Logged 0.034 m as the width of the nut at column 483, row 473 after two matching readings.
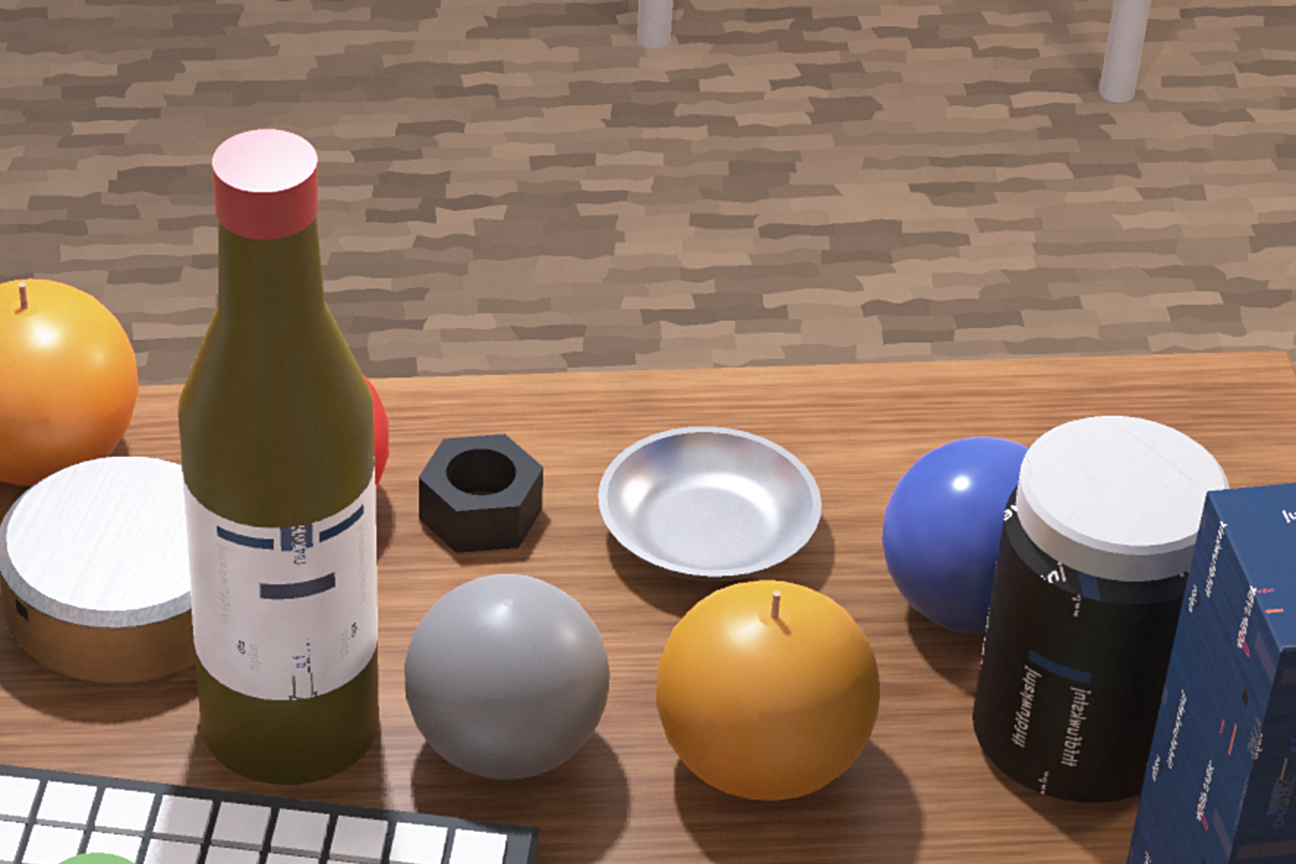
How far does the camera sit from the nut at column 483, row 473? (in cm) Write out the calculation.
Physical size ≈ 3.4 cm, as given
Edges: (419, 498), (542, 488)
Apparent size = √((542 − 419)² + (498 − 488)²) = 123 px
Focal length ≈ 3310 px
Distance = focal length × physical size ÷ apparent size = 3310 × 3.4 ÷ 123 = 91.5 cm
